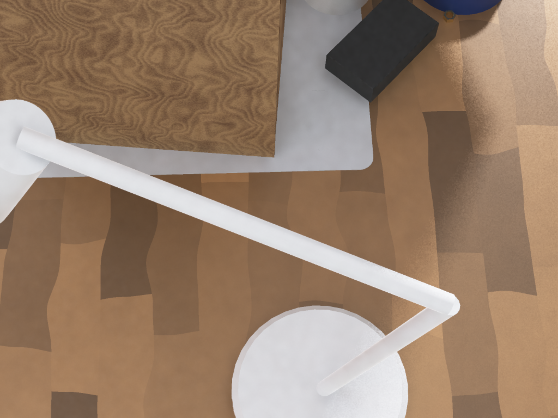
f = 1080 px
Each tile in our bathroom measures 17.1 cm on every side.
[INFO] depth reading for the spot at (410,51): 93 cm
